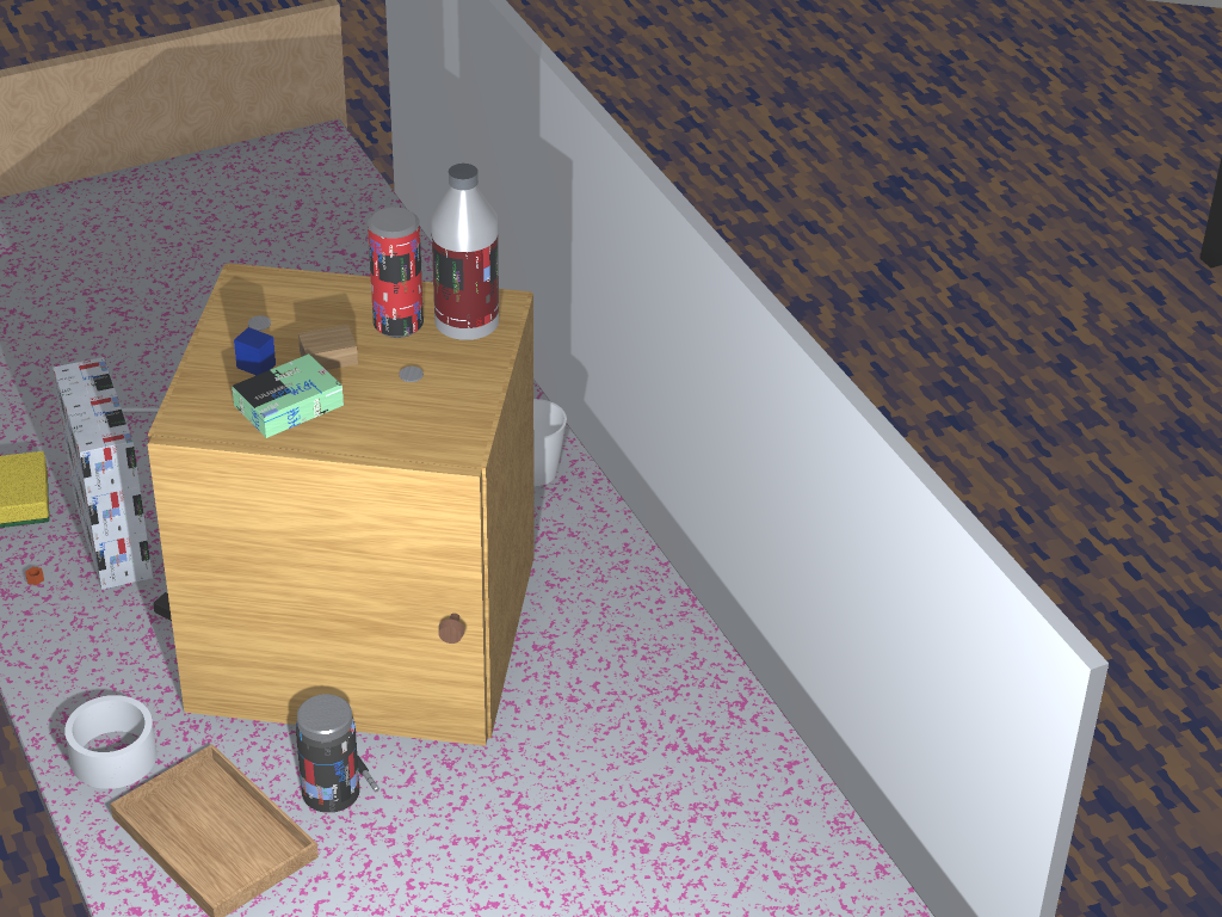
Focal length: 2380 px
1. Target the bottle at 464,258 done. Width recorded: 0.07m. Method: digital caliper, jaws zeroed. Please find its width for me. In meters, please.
0.07m wide.
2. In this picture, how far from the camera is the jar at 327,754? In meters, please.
The camera is 2.57m from the jar at 327,754.
